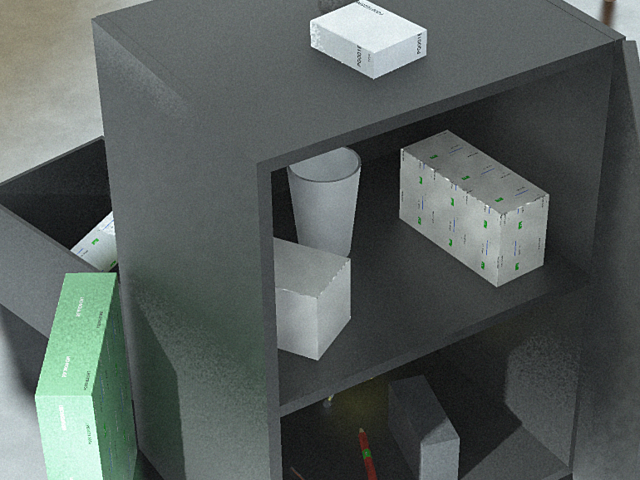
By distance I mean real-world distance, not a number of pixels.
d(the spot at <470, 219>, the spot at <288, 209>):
23 centimeters
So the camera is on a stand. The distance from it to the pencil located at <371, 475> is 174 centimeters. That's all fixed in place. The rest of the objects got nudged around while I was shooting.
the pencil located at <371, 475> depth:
174 centimeters
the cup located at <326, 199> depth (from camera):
157 centimeters
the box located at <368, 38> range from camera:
140 centimeters
